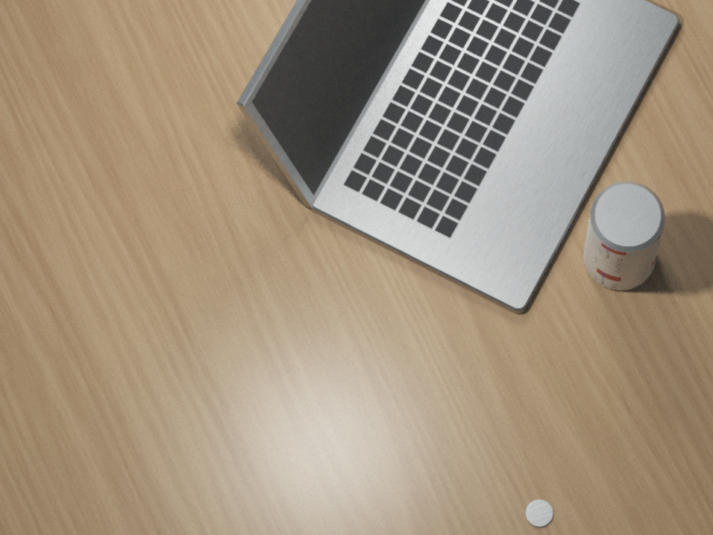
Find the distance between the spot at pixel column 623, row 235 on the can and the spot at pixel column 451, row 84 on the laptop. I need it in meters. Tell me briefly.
About 0.26 m.
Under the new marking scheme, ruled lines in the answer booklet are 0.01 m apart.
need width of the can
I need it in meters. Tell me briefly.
0.06 m or so.
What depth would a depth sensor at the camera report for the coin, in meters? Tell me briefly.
The depth is 2.55 m.
